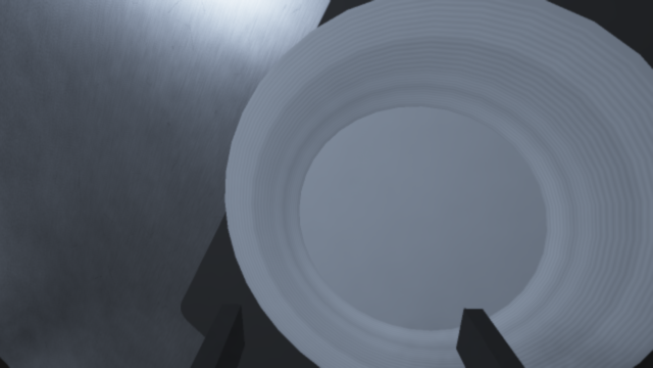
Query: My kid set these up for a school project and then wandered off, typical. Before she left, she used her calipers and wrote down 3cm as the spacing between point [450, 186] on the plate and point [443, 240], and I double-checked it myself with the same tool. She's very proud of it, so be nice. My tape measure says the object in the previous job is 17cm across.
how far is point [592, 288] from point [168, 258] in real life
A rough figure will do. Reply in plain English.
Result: As the crow flies, point [168, 258] to point [592, 288] is 27cm.
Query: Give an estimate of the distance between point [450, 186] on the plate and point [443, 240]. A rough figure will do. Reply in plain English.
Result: A straight line from point [450, 186] on the plate to point [443, 240] would be 3cm long.
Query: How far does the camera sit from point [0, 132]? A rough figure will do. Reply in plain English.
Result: Seen from the camera, point [0, 132] lies at a depth of 28cm.
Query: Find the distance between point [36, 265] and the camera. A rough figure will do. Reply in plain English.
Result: In camera coordinates, point [36, 265] has a depth of 31cm.
